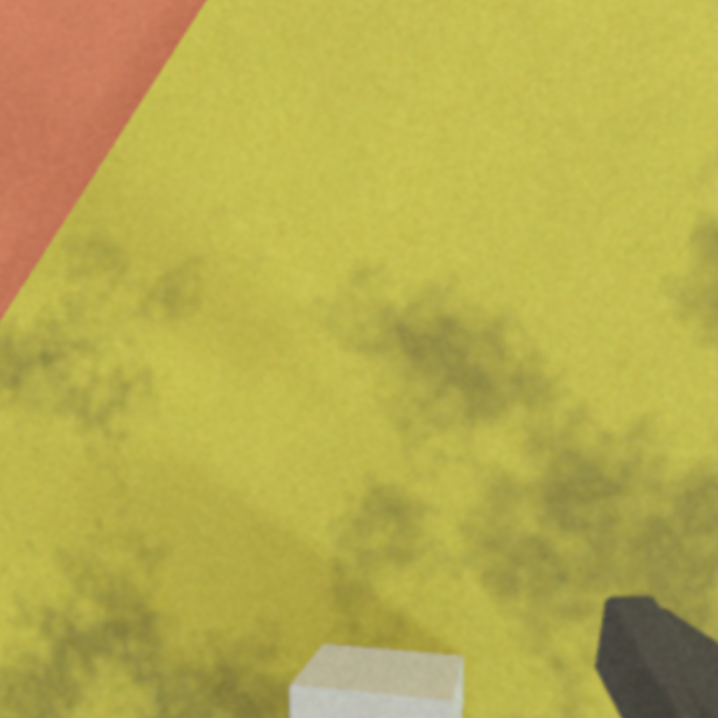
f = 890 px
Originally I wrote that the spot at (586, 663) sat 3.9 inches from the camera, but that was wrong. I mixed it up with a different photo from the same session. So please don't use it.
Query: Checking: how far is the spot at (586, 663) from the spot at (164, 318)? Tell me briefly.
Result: A string stretched from the spot at (586, 663) to the spot at (164, 318) would measure 3.2 inches.
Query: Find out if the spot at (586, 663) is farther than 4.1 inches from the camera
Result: yes
